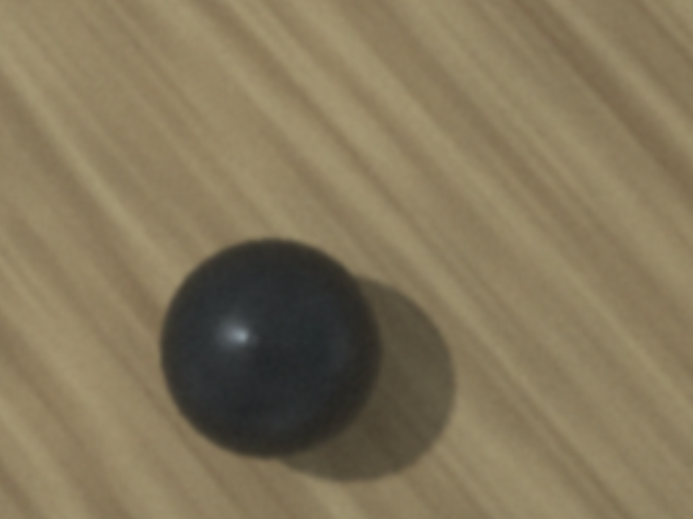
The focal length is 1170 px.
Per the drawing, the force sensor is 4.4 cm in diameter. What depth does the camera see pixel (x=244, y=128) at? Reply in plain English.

Somewhere near 23.7 cm.

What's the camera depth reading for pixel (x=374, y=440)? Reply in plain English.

Approximately 22.5 cm.

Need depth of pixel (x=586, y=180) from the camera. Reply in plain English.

Close to 22.9 cm.

